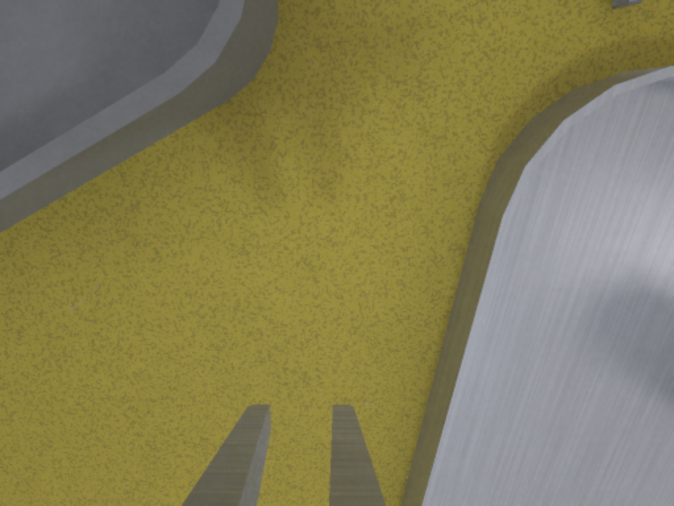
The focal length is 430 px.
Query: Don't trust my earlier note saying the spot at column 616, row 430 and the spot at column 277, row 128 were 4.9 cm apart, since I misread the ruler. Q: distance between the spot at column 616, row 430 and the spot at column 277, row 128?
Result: 21.5 cm
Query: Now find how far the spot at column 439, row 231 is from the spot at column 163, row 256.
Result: 11.6 cm
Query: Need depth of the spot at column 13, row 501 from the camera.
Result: 21.7 cm
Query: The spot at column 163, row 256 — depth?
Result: 17.9 cm
